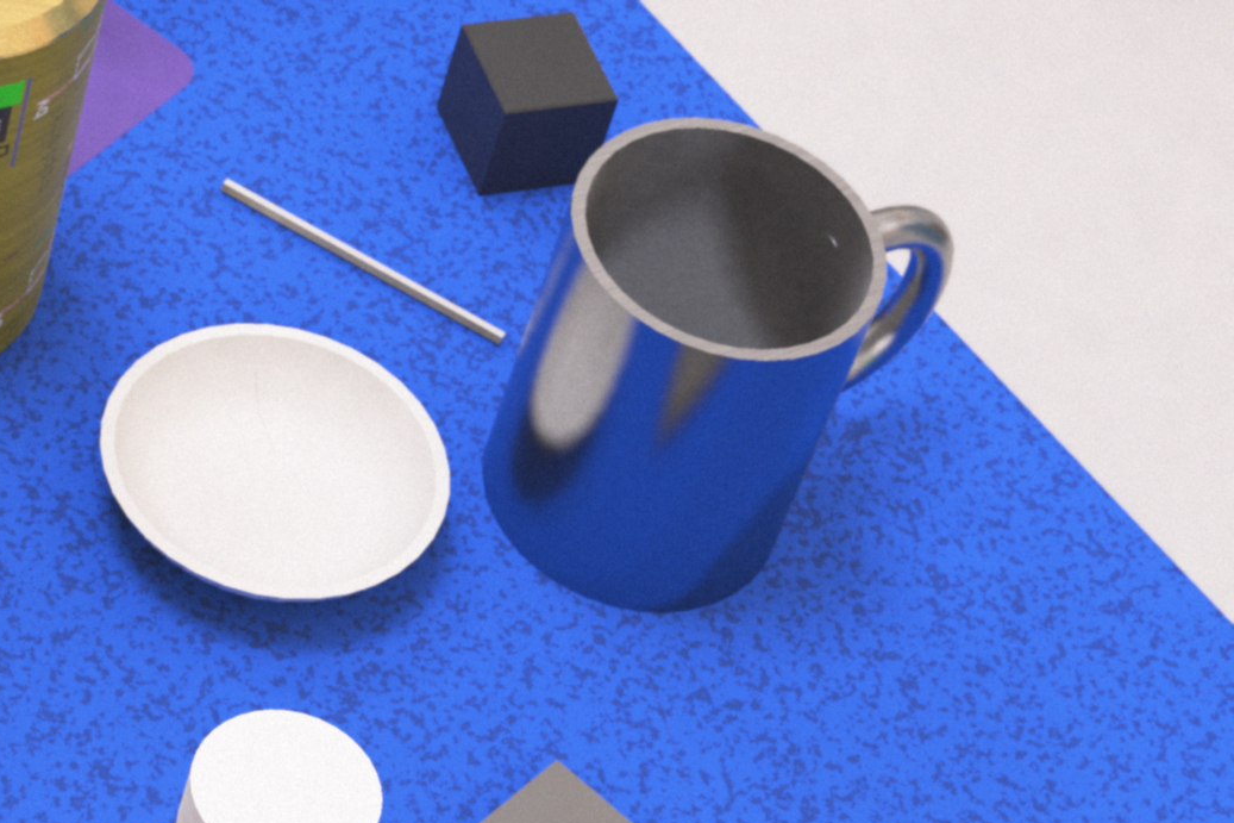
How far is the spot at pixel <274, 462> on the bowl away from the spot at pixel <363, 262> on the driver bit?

6.8 cm.

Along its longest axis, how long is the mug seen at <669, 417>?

10.9 cm.

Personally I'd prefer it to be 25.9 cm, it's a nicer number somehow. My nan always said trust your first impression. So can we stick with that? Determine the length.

10.9 cm.

